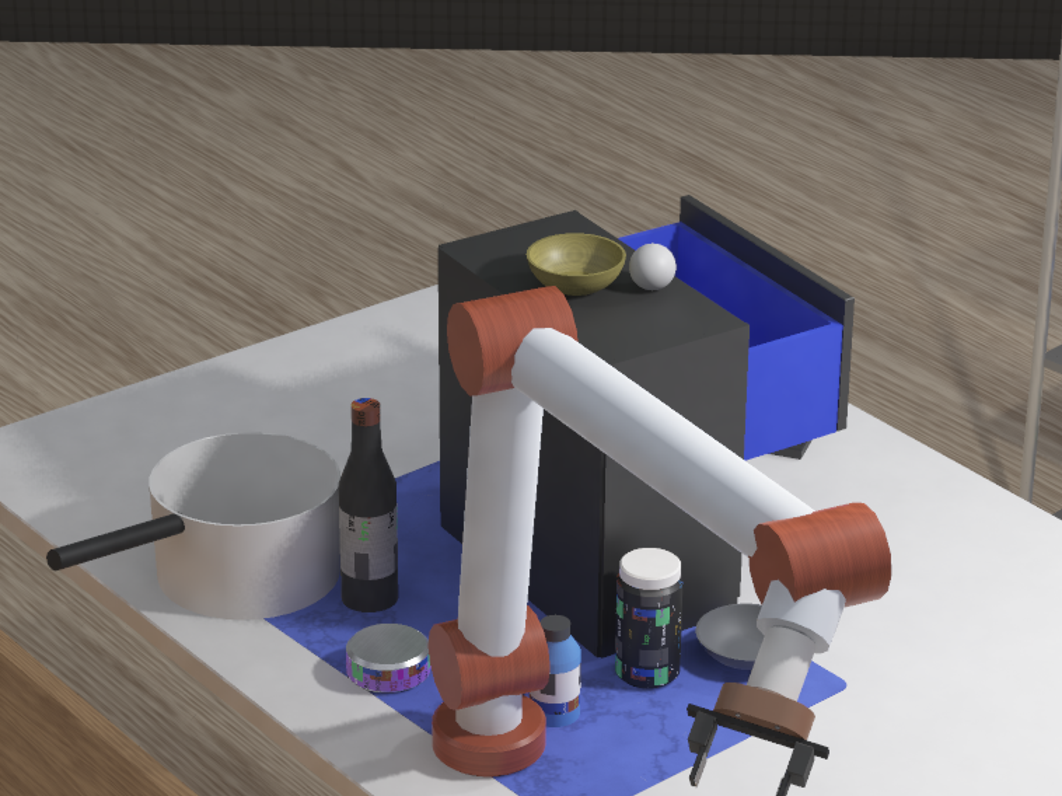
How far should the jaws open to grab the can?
Looks like 0.08 m.
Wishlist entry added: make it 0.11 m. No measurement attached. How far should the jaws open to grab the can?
0.08 m
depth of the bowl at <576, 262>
That's 3.24 m.
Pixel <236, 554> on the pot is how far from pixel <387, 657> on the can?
It's about 0.21 m.
